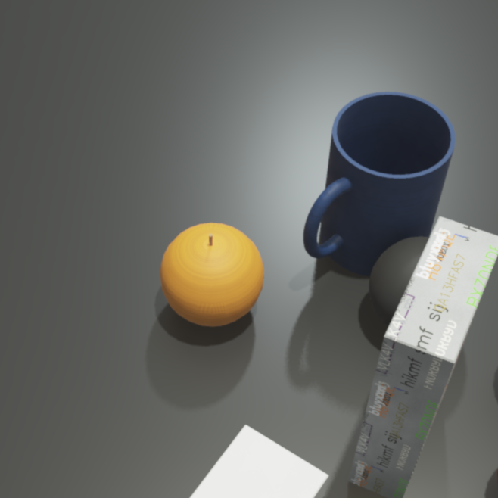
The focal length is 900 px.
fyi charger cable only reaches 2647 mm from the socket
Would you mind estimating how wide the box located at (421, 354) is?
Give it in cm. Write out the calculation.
Depth: about 44.5 cm
Endpoints: (382, 343), (452, 371)
Size in pixels = sqrt((452 - 382)^2 + (371 - 343)^2) = 75 px
Real size = depth * size in pixels / focal length = 44.5 * 75 / 900 = 3.7 cm
